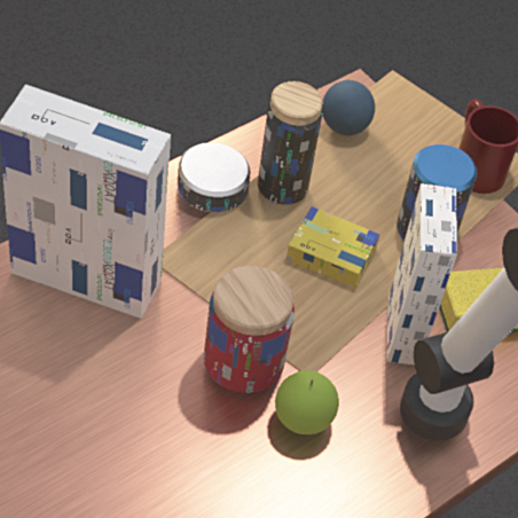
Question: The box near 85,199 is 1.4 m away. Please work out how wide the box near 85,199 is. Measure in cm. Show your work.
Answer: Depth ≈ 140.0 cm (your figure)
Edge pixels: (3, 174), (164, 229)
Apparent size = √((164 - 3)² + (229 - 174)²) = 170 px
Focal length ≈ 1340 px
Physical size = depth · apparent size / focal length = 140.0 · 170 / 1340 = 17.8 cm
